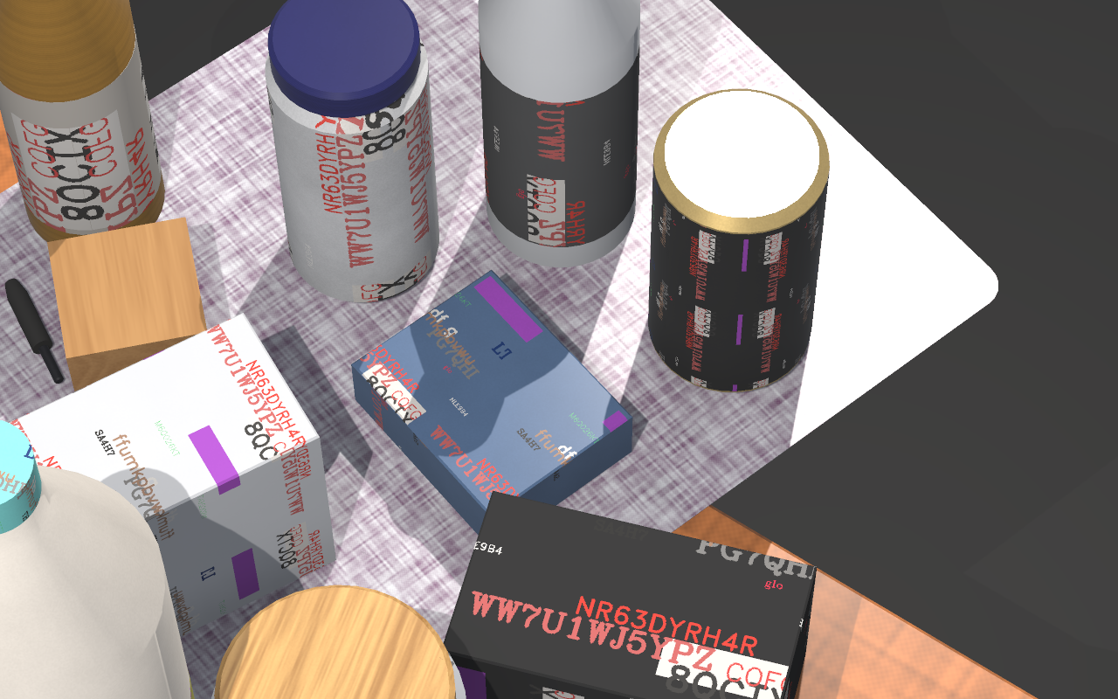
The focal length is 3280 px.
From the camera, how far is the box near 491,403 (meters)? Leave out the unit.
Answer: 1.3
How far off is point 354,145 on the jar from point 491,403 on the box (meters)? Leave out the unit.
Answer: 0.1
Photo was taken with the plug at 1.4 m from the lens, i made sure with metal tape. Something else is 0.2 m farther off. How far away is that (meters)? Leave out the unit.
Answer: 1.6
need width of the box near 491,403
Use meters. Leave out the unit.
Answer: 0.1
